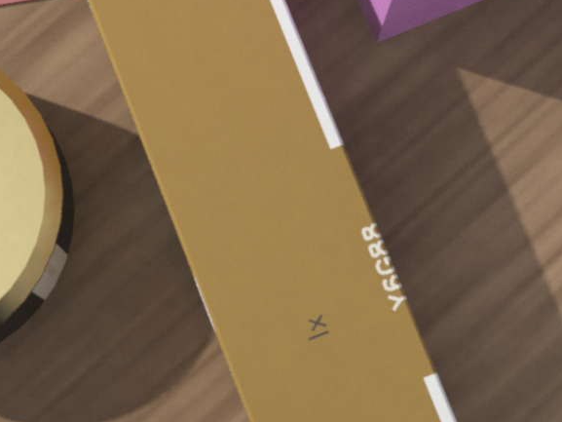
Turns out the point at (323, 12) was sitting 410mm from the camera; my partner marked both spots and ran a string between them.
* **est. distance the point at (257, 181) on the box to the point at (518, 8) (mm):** 104
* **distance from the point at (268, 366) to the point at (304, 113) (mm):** 65
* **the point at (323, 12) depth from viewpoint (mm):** 410
